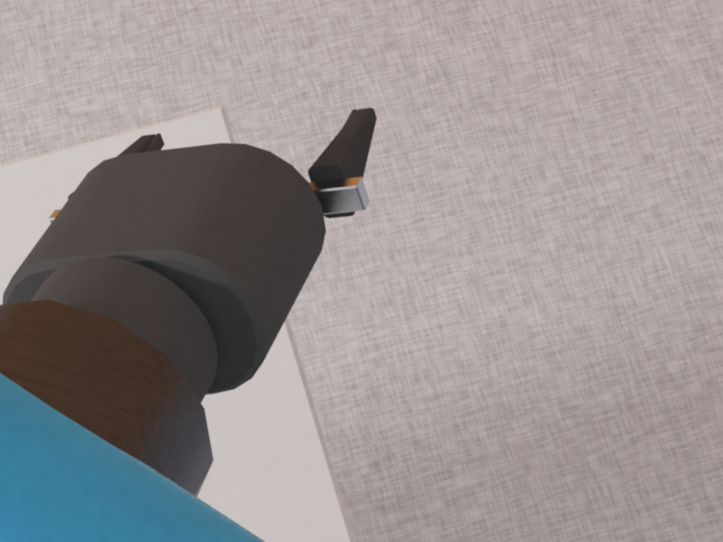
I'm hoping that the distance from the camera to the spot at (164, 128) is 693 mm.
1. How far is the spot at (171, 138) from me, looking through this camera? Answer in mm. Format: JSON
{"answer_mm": 824}
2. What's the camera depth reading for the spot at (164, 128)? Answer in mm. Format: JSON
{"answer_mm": 826}
